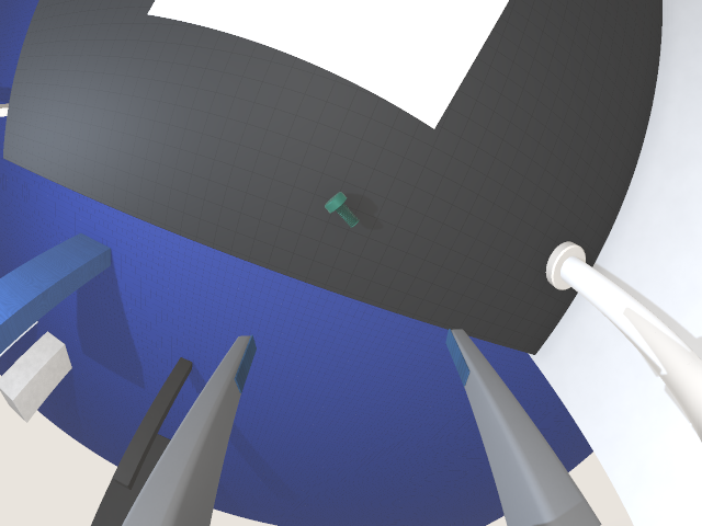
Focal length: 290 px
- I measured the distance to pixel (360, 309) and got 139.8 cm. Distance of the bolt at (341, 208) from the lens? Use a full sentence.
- The bolt at (341, 208) has a depth from the camera of 42.2 cm.
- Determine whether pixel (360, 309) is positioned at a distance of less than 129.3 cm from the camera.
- nope
